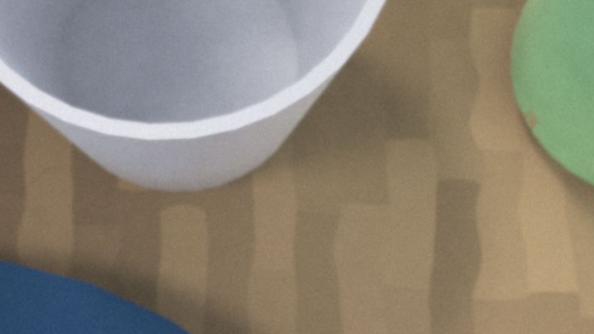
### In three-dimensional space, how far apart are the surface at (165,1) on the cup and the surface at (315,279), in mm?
~79 millimeters

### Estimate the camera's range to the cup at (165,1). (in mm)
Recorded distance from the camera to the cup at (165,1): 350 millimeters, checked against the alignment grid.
350 millimeters

